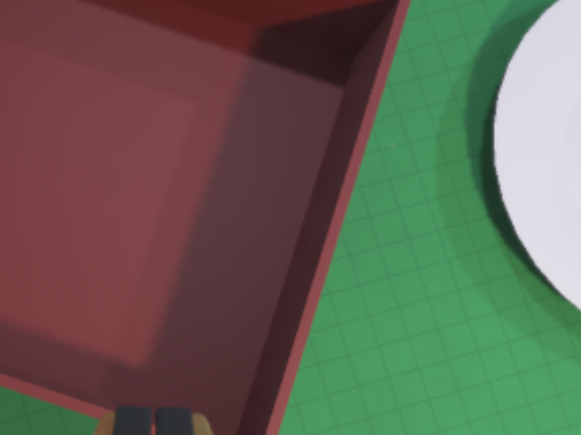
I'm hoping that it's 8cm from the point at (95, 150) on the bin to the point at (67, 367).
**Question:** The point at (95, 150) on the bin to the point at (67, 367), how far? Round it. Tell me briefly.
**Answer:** Approximately 9cm.

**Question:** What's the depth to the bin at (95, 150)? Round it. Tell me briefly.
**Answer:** Approximately 30cm.

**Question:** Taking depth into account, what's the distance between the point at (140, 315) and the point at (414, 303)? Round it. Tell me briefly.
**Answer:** approx 12cm

